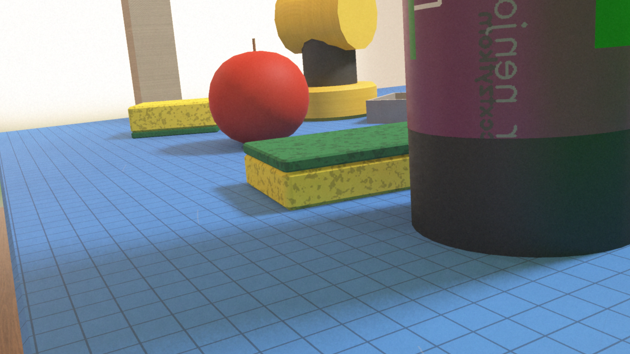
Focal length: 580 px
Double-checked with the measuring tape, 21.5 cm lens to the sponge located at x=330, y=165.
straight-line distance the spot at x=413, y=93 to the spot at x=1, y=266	262.2 cm
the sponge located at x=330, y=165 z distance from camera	21.5 cm
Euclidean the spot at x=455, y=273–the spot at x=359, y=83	36.1 cm
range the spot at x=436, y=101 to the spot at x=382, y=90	63.5 cm
